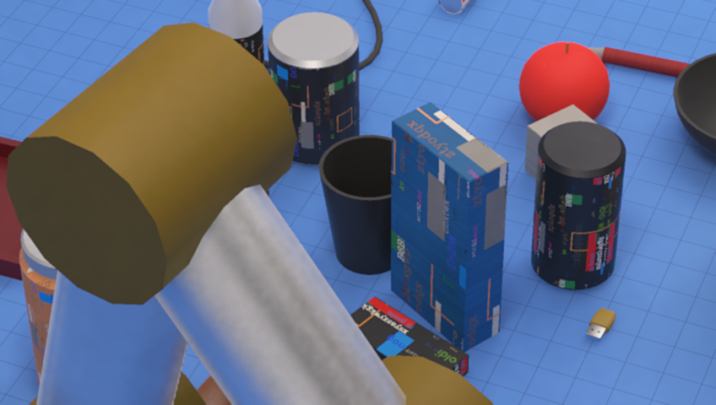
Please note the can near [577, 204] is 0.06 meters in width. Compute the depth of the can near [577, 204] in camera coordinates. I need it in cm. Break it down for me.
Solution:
Physical size = 6.0 cm, as given
Edges: (535, 202), (620, 208)
Size in pixels = √((620 - 535)² + (208 - 202)²) = 85 px
Focal length ≈ 2090 px
Distance = focal length · physical size / size in pixels = 2090 · 6.0 / 85 = 147.5 cm
